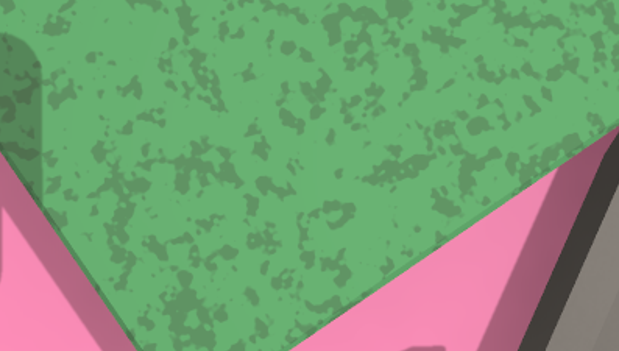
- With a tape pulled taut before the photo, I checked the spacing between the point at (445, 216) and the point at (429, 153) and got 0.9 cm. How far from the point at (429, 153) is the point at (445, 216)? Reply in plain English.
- Straight line: 0.9 cm.
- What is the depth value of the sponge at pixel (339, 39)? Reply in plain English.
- It's 13.2 cm away.
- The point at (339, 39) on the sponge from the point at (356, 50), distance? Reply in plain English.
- 0.3 cm
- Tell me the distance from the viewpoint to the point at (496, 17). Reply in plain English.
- 13.1 cm.
